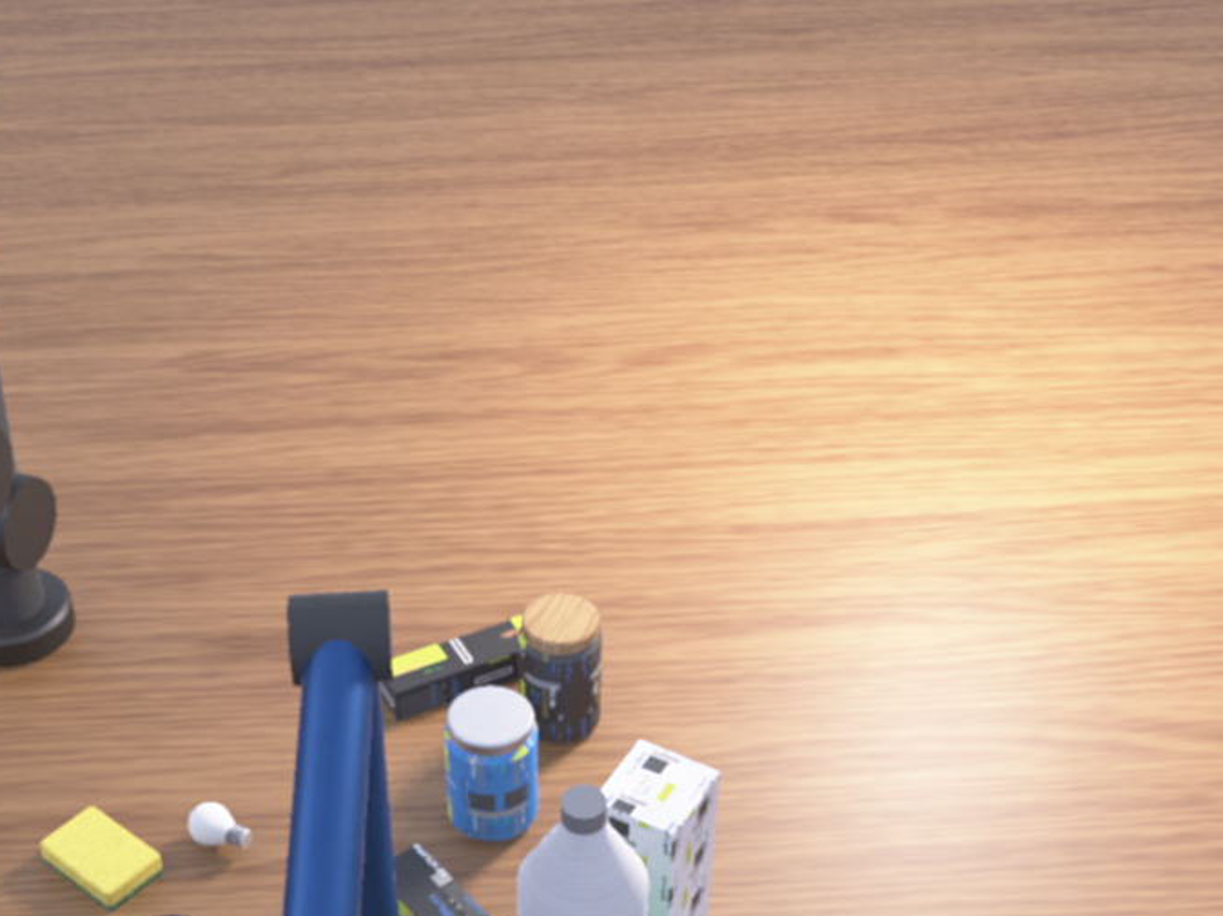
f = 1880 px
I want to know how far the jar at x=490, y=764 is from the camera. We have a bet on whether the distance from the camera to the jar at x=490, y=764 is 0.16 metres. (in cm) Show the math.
Real size ≈ 7.3 cm
Edges: (447, 764), (536, 764)
Size in pixels = 536 - 447 = 89 px
Depth = focal length × real size / size in pixels = 1880 × 7.3 / 89 = 154.2 cm
